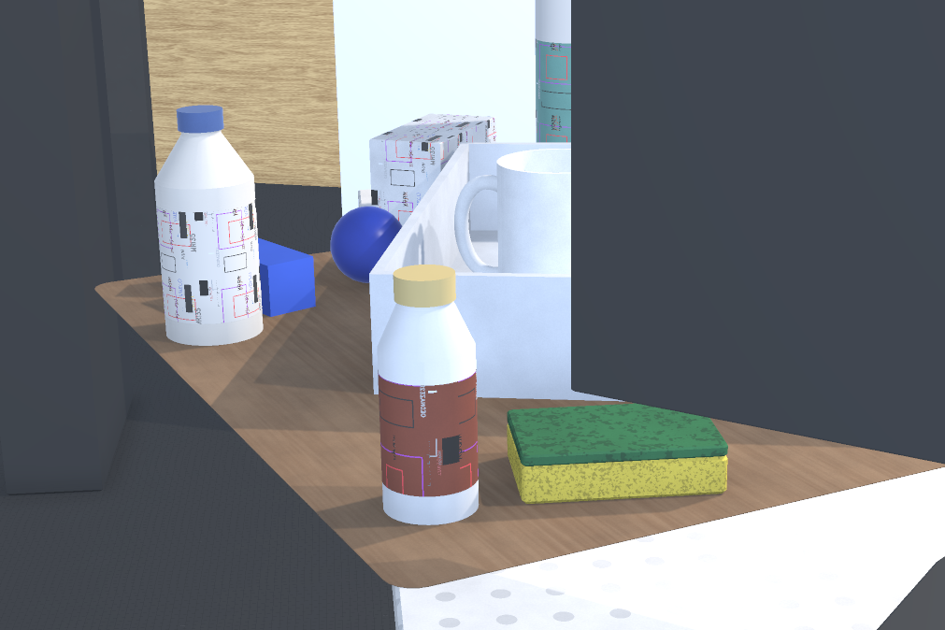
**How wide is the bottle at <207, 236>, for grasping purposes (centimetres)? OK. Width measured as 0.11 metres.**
It's 11 centimeters.

